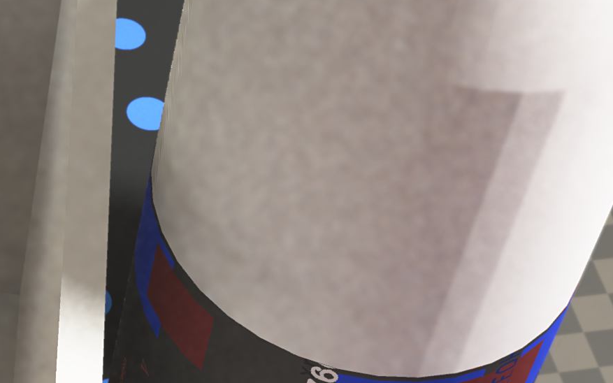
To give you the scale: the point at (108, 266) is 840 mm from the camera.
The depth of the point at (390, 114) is 491 mm.
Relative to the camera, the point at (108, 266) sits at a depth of 840 mm.
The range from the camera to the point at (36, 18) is 712 mm.
